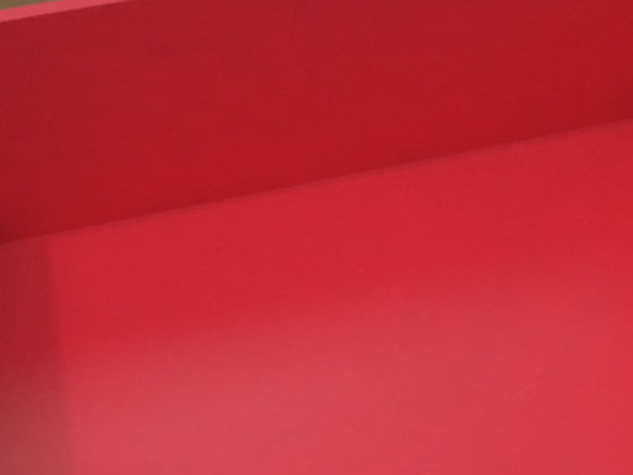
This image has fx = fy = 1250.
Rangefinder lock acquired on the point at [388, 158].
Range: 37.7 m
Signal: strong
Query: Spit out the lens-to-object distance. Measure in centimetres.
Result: That 37.7 m doesn't fit this picture. I'd estimate 37.7 centimeters.
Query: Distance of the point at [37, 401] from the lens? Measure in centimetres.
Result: 33.1 centimeters.
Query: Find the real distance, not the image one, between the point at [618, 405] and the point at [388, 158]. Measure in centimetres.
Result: 10.4 centimeters.
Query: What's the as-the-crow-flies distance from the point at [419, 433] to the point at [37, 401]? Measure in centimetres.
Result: 10 centimeters.
